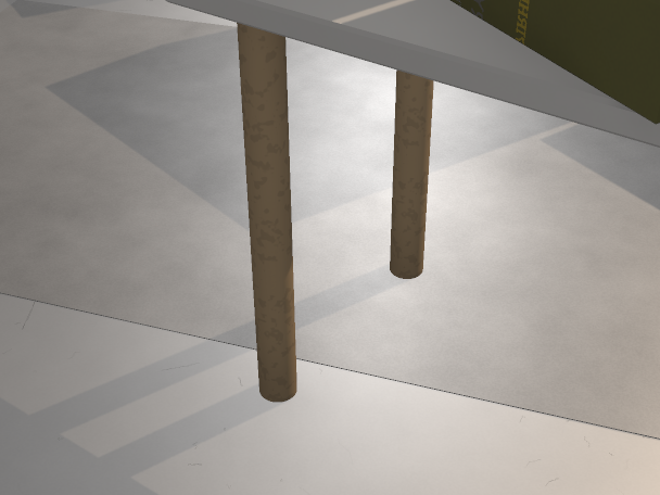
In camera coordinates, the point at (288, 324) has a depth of 35.2 centimetres.
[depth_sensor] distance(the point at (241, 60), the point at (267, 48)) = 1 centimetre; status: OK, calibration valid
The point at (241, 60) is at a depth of 31.2 centimetres.
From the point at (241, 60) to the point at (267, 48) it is 1 centimetre.
